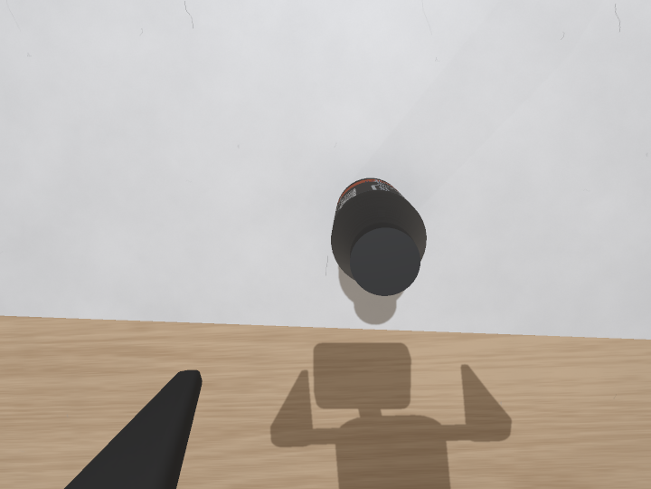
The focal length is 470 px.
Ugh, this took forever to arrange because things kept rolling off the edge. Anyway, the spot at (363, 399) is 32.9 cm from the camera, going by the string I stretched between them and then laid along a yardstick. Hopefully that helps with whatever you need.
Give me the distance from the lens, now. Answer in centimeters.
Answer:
32.9 cm
